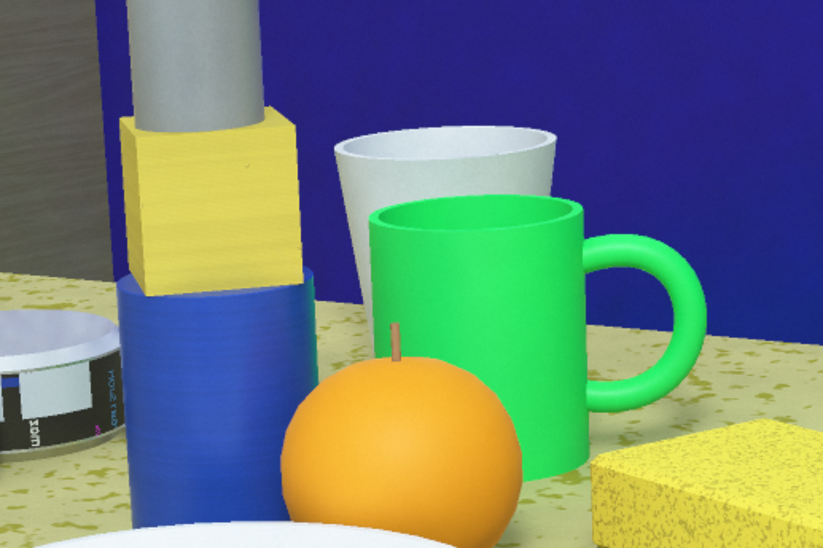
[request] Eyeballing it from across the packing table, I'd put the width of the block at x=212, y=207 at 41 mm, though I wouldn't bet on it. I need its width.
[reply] 48 mm
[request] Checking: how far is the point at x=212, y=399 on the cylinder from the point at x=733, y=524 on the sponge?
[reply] 149 mm
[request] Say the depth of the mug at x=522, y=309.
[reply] 891 mm
